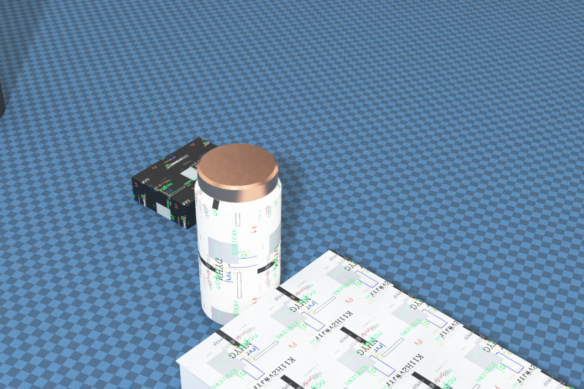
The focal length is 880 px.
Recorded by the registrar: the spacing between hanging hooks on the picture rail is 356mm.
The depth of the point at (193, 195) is 788mm.
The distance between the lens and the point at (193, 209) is 786mm.
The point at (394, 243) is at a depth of 781mm.
